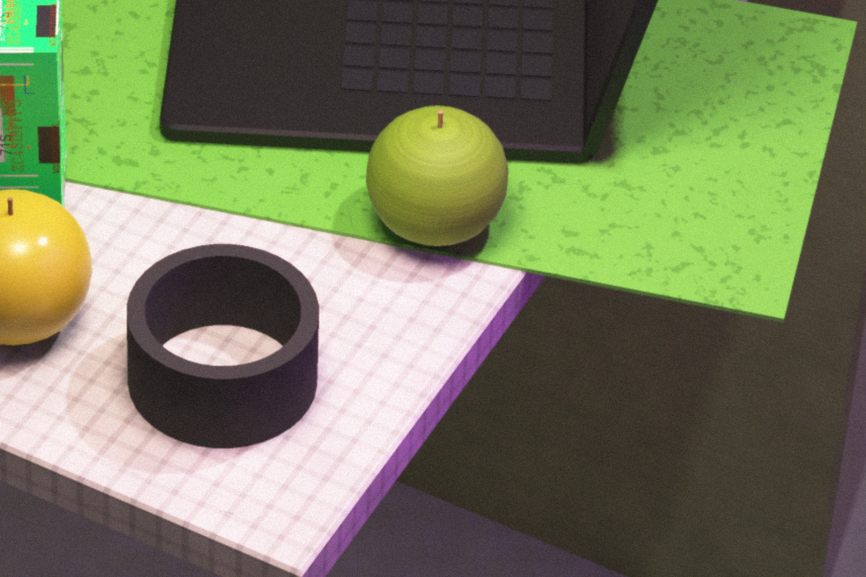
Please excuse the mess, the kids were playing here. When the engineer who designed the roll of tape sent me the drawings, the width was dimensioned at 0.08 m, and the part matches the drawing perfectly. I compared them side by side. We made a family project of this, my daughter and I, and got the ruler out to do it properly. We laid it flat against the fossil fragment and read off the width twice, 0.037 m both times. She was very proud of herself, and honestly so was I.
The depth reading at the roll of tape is 1.58 m.
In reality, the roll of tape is 0.08 m wide.
